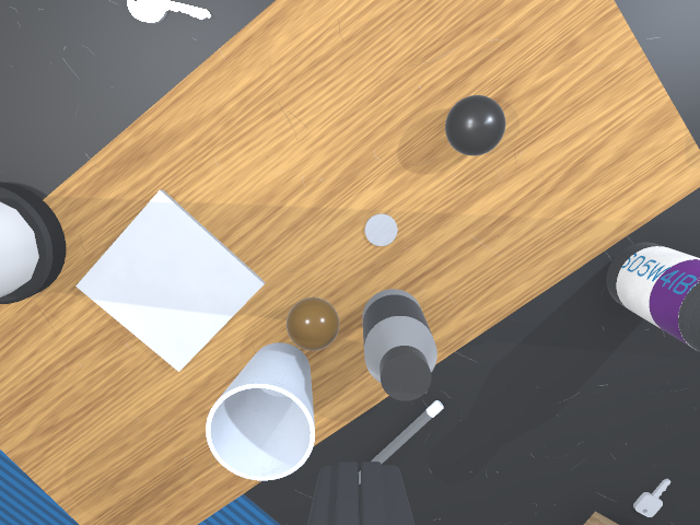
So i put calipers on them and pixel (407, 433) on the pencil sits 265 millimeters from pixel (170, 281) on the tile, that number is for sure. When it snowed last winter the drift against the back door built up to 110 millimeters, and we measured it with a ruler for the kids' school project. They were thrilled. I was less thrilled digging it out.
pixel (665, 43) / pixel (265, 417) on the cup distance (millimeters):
460
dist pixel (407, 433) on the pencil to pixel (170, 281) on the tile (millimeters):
265
